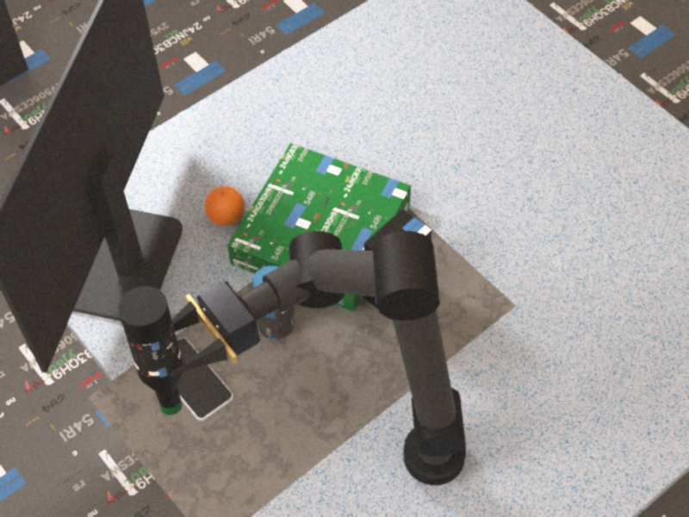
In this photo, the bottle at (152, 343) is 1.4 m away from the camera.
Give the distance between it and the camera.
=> 1.4 m
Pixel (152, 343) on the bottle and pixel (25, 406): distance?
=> 1.3 m
